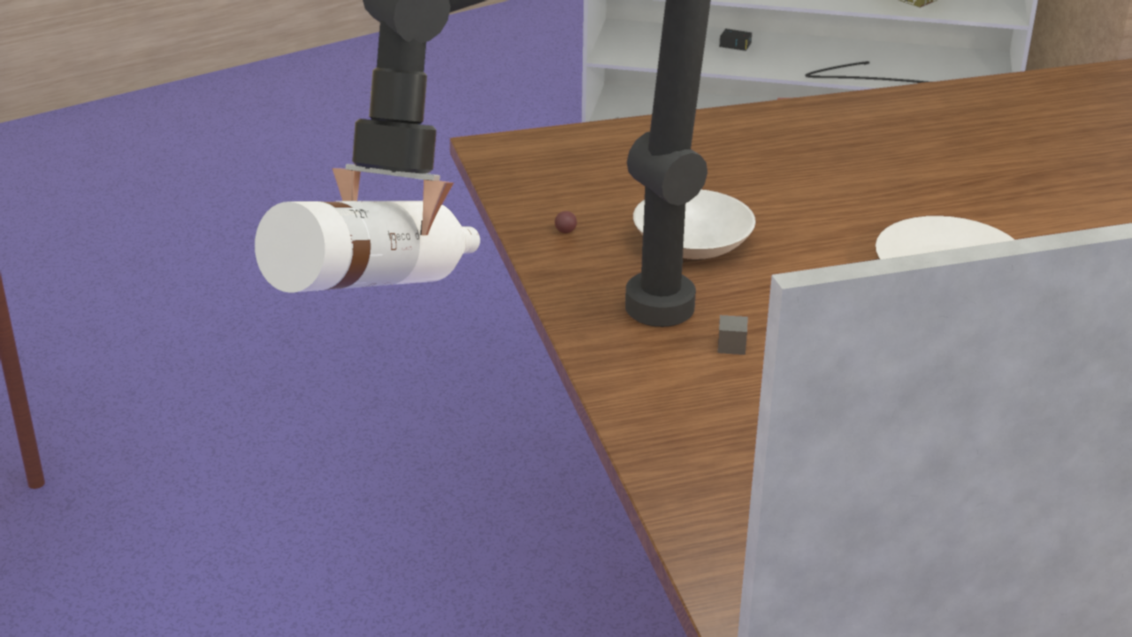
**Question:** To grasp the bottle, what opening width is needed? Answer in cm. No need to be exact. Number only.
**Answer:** 8

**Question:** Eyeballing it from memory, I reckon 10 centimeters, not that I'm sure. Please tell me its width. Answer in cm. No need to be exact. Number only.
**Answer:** 8

